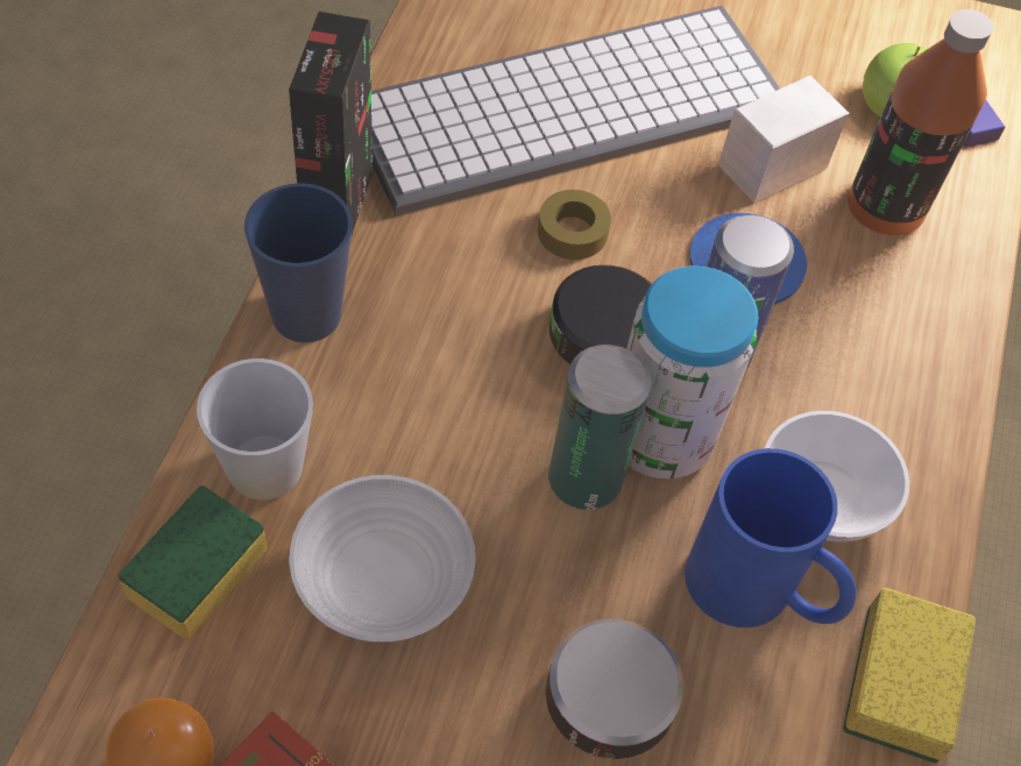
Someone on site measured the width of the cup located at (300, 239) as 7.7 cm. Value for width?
7.7 cm
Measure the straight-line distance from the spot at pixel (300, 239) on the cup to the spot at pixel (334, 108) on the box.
12.1 cm
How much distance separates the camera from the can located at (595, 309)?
114.4 cm
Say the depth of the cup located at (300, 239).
114.9 cm
